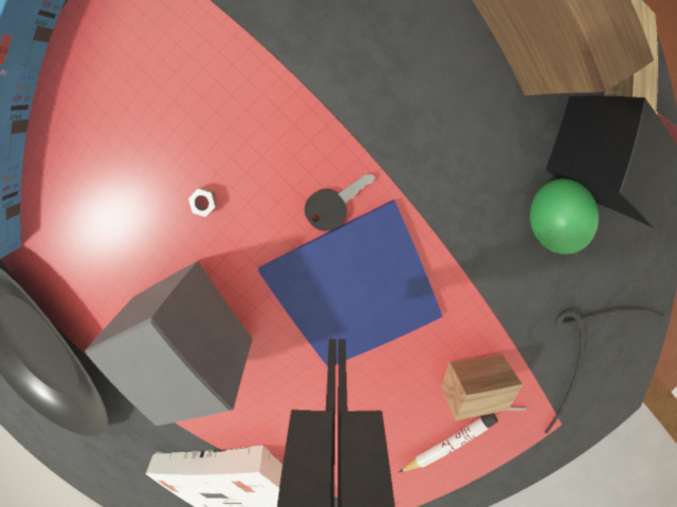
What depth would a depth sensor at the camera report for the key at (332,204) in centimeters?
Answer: 14.9
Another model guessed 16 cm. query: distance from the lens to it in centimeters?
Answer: 14.9
